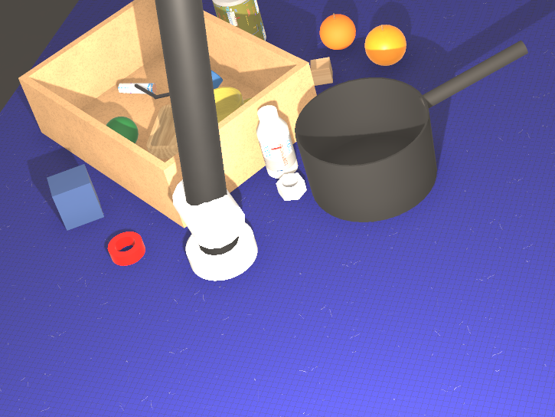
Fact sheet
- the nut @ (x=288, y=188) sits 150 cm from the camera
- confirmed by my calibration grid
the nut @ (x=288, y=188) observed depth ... 150 cm.
